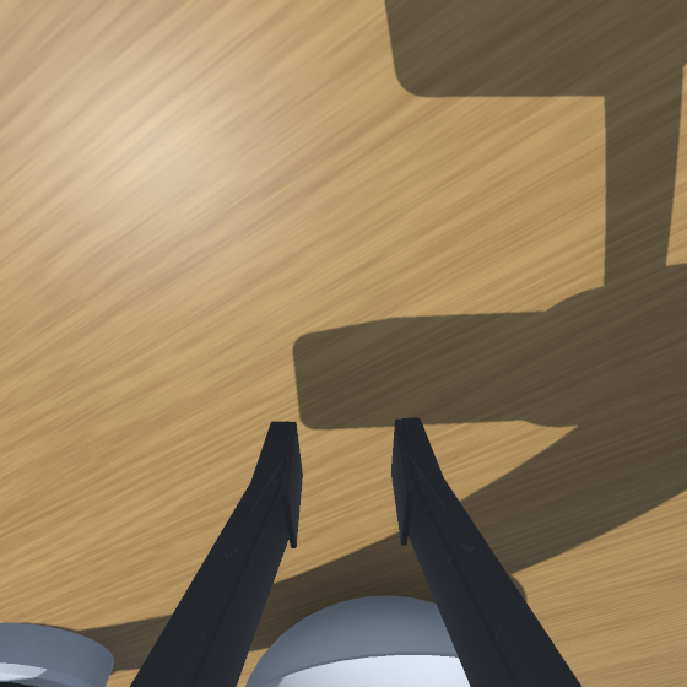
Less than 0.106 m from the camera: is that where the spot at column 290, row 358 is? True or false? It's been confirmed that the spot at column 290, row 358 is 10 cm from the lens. true
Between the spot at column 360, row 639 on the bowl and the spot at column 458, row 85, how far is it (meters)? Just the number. 0.164
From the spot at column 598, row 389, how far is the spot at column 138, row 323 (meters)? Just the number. 0.126
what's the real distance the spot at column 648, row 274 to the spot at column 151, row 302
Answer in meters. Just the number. 0.118
